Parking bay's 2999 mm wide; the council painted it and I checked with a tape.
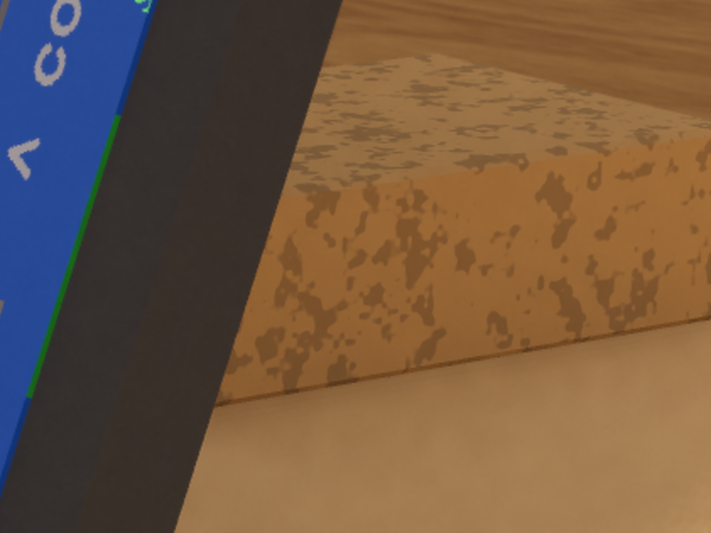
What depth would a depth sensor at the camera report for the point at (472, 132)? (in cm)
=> Looks like 57.2 cm.
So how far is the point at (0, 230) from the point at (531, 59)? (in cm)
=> roughly 272.8 cm
